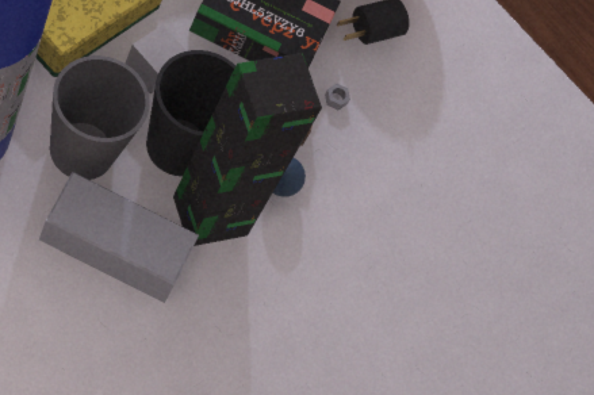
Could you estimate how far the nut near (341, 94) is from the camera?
1.46 m
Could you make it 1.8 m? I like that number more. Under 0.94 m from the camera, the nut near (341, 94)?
no
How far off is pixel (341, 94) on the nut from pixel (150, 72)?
0.15 m
